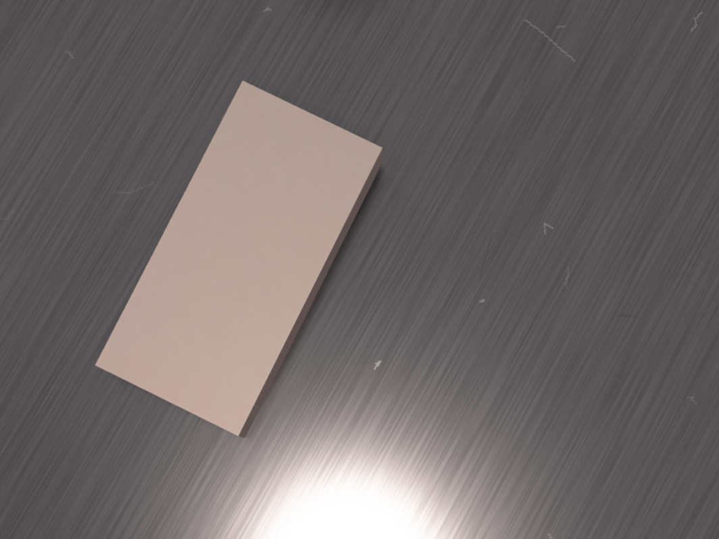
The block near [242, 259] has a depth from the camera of 45.2 centimetres.
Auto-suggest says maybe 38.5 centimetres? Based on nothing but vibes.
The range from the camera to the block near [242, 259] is 45.2 centimetres.
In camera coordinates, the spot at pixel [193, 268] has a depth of 45.2 centimetres.
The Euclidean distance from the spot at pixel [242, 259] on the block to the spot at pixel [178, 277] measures 2.1 centimetres.
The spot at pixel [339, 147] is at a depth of 45.7 centimetres.
